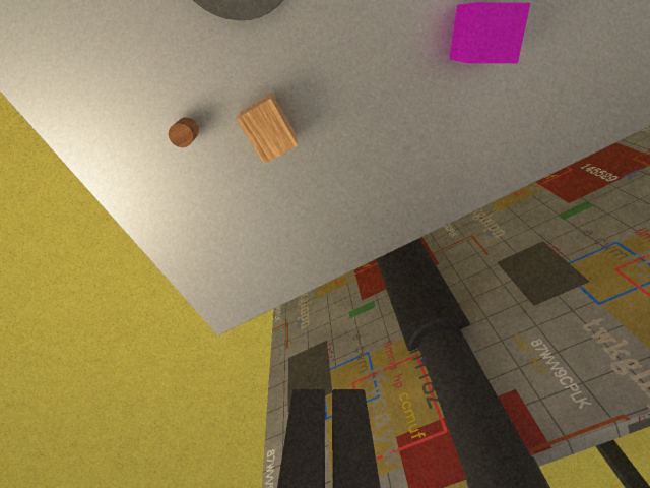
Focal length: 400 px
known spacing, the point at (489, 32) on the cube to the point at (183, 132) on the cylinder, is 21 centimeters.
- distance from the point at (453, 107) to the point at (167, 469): 181 centimeters.
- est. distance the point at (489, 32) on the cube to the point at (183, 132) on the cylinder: 21 centimeters.
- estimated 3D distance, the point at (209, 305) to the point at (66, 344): 119 centimeters.
